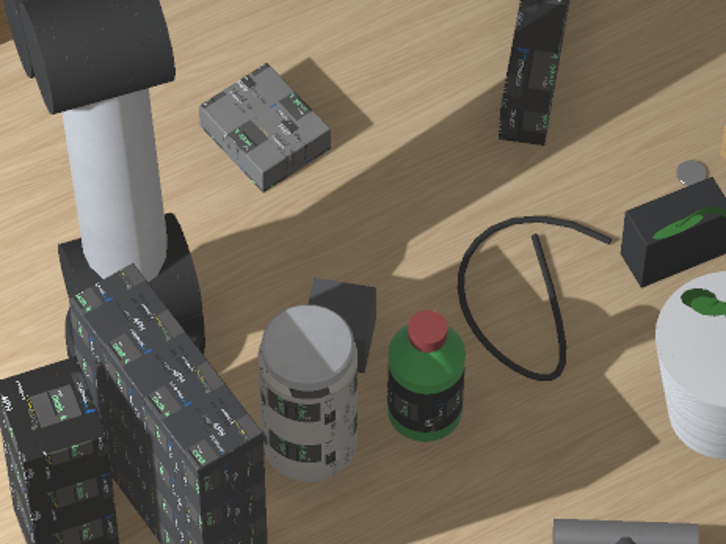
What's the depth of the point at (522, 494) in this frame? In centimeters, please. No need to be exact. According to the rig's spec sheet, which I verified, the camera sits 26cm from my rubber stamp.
~281cm.

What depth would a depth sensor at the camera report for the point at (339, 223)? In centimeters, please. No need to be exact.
~294cm.

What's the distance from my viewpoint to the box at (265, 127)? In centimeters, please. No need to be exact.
~296cm.

